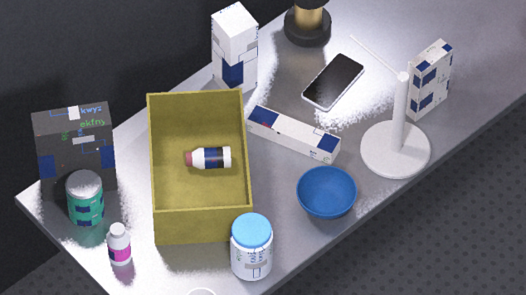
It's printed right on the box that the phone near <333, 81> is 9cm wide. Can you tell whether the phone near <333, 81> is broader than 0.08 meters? yep
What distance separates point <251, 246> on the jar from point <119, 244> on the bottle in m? 0.35 meters
